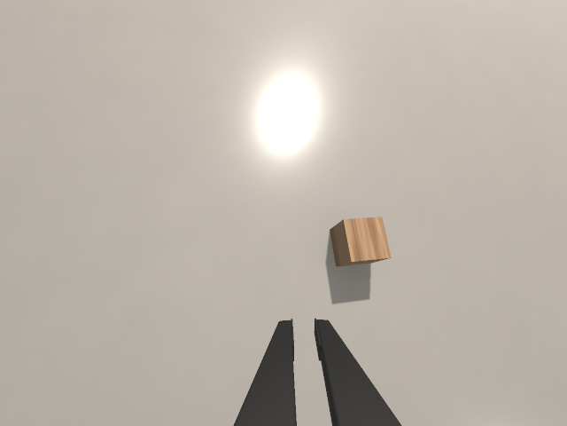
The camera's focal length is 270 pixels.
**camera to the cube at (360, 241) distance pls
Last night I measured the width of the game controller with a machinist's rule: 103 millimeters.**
approx. 213 millimeters

